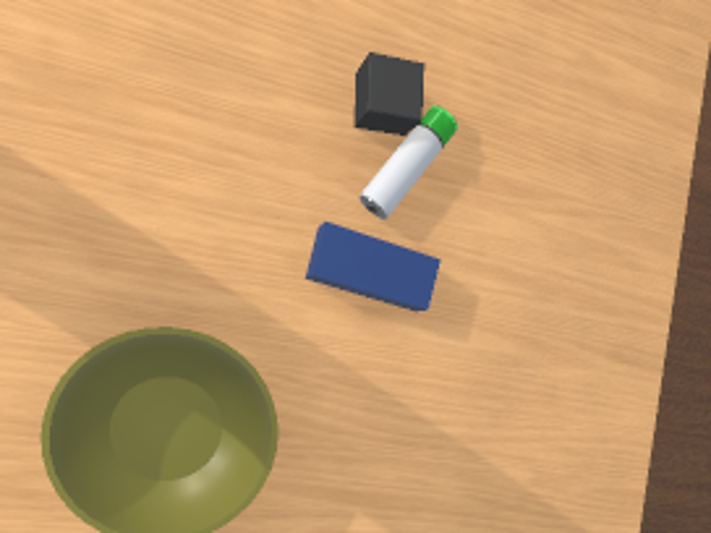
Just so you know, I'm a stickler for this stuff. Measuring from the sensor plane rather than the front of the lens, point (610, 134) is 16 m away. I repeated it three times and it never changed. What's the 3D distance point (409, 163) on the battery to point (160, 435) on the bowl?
~7 inches
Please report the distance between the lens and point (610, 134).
I think there's been a mix-up: it looks like 16 inches, not 16 m.
